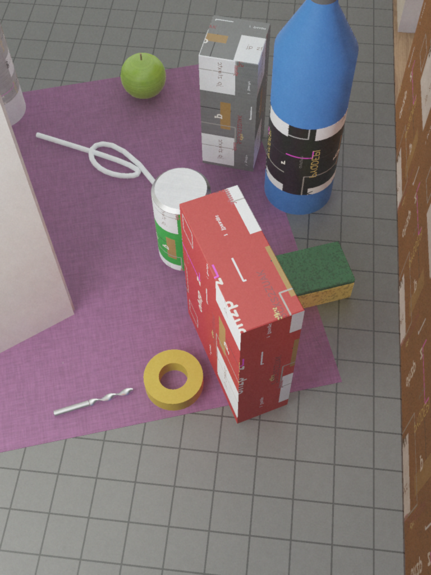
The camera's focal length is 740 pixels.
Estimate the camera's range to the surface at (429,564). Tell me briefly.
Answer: 112.1 cm, roughly.
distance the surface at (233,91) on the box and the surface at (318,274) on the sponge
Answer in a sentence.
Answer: The distance is about 23.8 cm.
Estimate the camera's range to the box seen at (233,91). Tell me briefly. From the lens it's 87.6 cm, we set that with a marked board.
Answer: 87.6 cm from the camera.
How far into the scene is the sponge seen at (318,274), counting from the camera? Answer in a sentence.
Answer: The camera is 85.8 cm from the sponge seen at (318,274).
